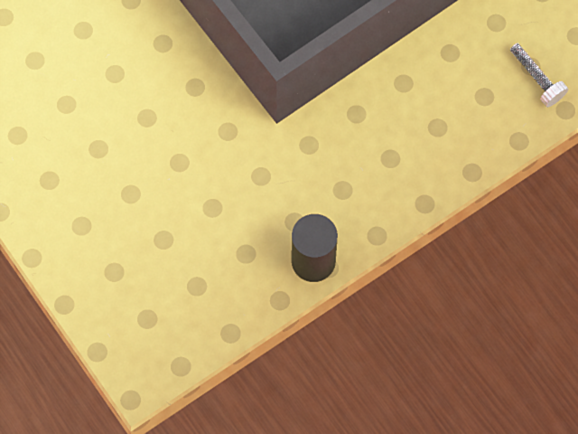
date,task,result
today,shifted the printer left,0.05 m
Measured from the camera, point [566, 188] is 2.42 m away.
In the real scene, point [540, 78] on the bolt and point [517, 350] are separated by 0.84 m, point to point.
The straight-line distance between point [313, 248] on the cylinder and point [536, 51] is 0.23 m.
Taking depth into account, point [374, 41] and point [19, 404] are 0.91 m apart.
